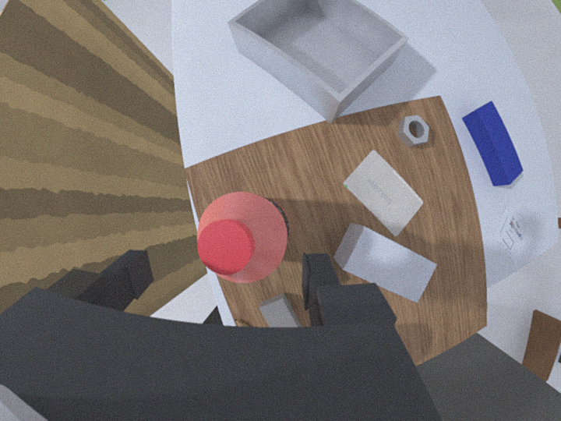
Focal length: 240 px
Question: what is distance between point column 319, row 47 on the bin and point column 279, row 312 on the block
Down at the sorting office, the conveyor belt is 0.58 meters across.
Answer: 0.312 meters

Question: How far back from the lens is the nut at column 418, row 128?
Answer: 0.237 meters

